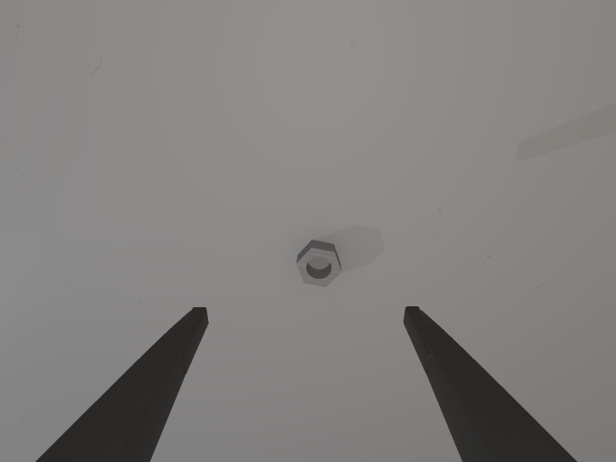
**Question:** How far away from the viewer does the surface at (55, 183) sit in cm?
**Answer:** ~20.3 cm

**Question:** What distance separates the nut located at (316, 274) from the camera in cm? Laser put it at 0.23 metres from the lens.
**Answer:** 23 cm

